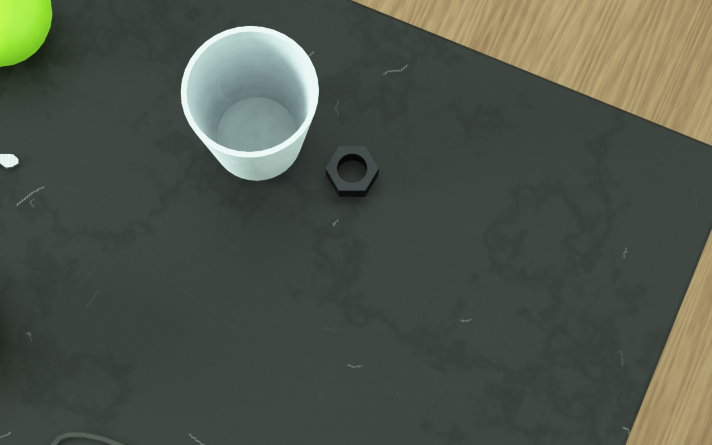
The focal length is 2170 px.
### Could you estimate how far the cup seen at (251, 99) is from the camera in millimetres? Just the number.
1225

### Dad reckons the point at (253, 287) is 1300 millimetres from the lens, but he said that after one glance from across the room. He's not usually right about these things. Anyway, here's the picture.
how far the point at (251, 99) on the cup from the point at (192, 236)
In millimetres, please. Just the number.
85

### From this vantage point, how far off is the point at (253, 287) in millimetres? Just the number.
1202

